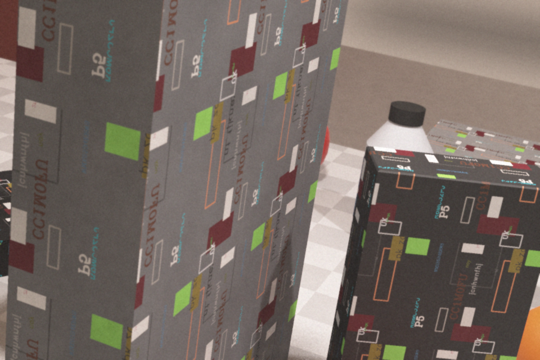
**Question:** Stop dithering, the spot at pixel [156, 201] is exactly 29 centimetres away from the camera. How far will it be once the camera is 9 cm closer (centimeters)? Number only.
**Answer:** 20

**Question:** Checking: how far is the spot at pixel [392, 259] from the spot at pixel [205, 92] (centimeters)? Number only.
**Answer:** 12.6

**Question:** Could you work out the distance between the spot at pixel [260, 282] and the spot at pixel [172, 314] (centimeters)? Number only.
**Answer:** 8.9

